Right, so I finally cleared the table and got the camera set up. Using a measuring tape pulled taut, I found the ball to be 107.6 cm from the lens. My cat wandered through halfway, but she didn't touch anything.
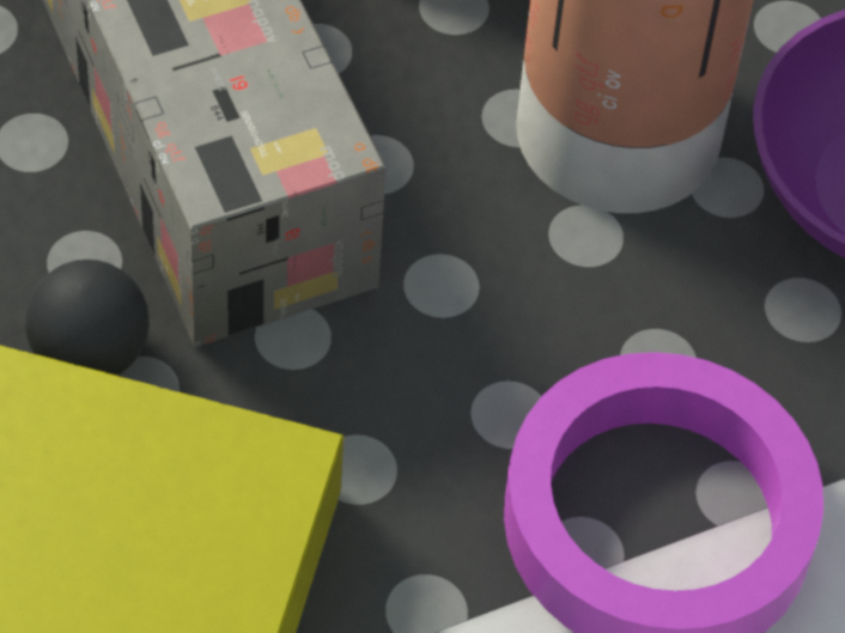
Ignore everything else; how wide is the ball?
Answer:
Roughly 4.6 cm
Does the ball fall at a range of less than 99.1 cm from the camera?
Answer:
No
